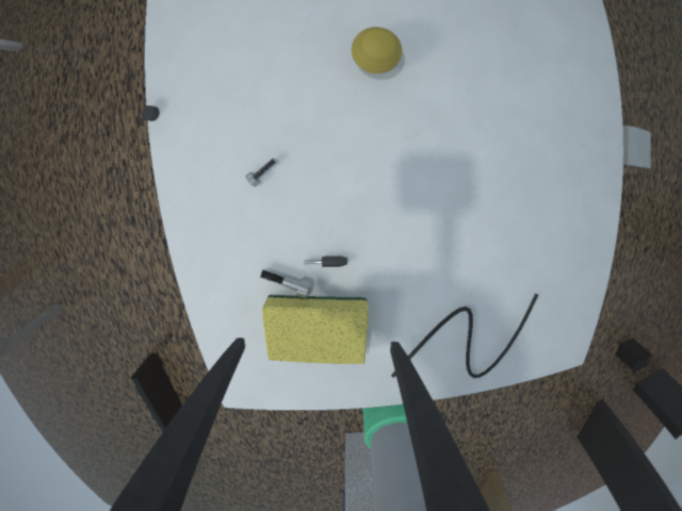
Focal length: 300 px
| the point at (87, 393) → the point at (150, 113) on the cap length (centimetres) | 262 |
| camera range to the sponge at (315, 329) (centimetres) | 29 |
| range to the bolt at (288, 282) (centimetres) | 29 |
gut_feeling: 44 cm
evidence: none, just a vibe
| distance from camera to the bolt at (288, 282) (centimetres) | 29 |
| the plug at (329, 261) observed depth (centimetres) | 28 |
